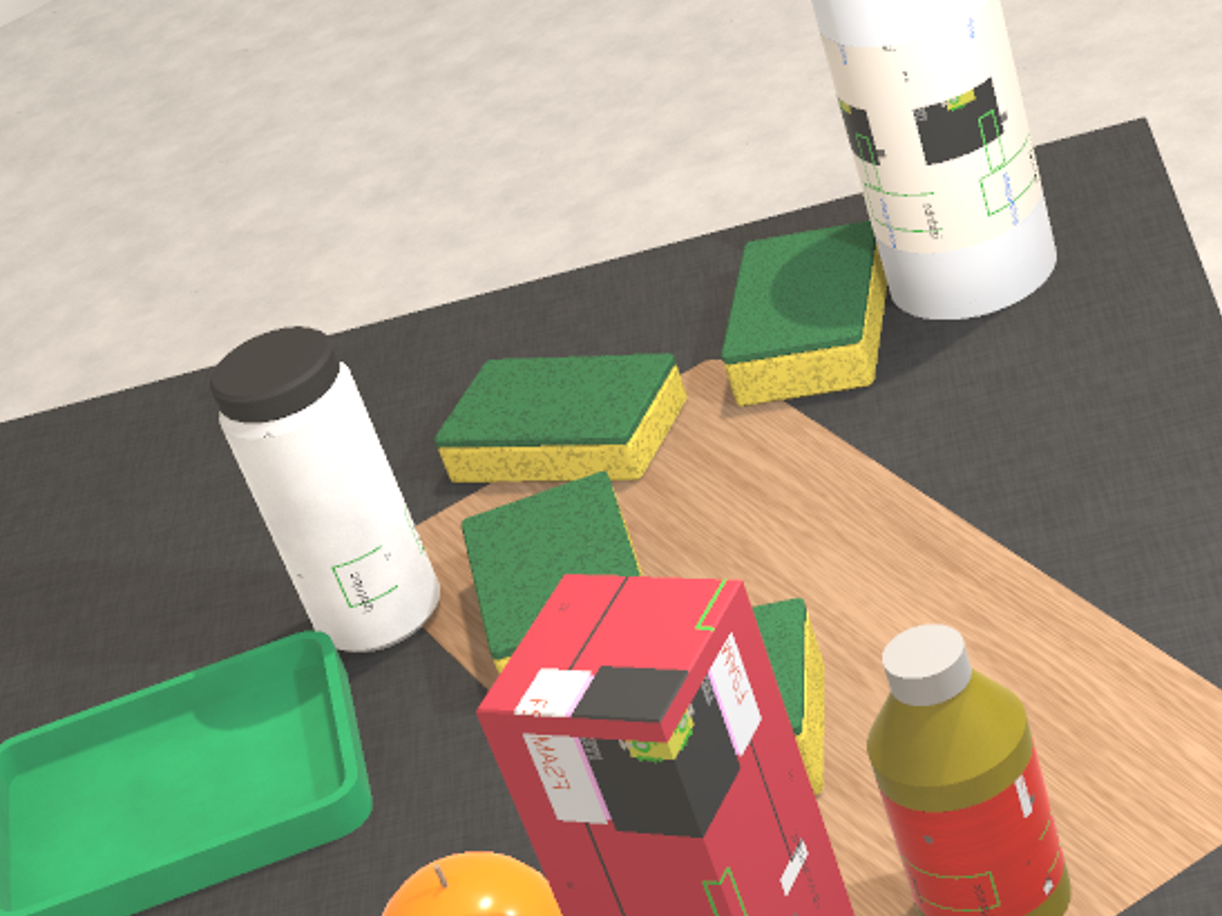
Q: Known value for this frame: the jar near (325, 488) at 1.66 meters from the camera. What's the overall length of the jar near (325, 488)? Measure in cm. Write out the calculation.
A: Depth ~ 166.0 cm (your figure)
Edges: (258, 335), (390, 643)
Size in the image = sqrt((390 - 258)**2 + (643 - 335)**2) = 335 px
Focal length ~ 2730 px
Real size = depth * size in the image / focal length = 166.0 * 335 / 2730 = 20.4 cm
